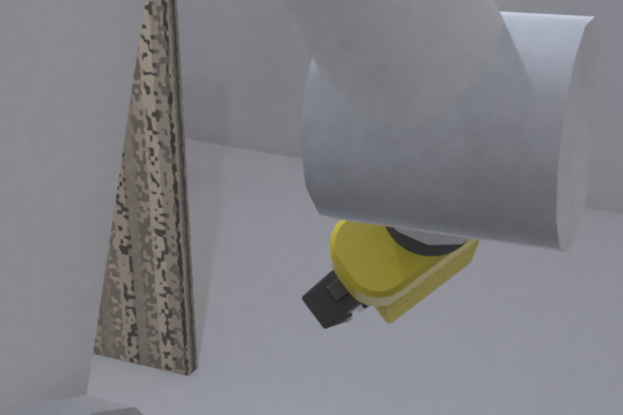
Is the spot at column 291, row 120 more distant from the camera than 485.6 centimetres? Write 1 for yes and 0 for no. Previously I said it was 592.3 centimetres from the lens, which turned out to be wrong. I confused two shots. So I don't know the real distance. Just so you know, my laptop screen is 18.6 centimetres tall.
0.
